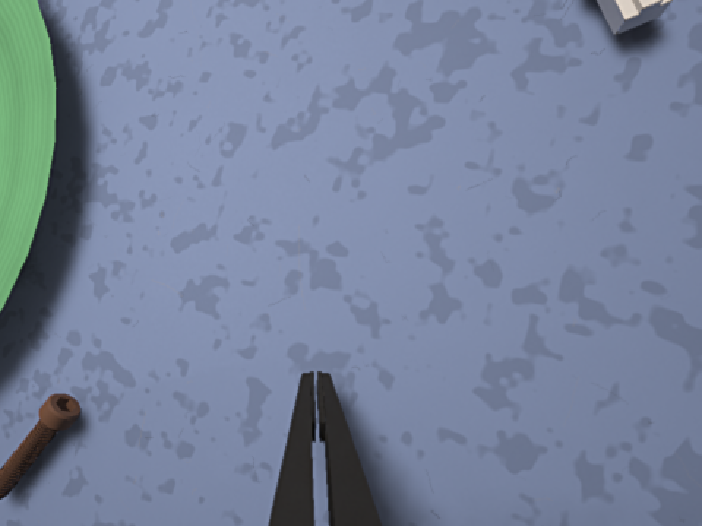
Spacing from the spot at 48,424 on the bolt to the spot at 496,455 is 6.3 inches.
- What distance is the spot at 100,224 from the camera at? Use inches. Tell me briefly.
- The depth of the spot at 100,224 is 6.6 inches.
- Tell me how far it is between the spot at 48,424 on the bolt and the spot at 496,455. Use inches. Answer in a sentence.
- As the crow flies, the spot at 48,424 on the bolt to the spot at 496,455 is 6.3 inches.
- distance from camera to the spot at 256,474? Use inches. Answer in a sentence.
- Along the camera's viewing axis, the spot at 256,474 is 5.7 inches out.
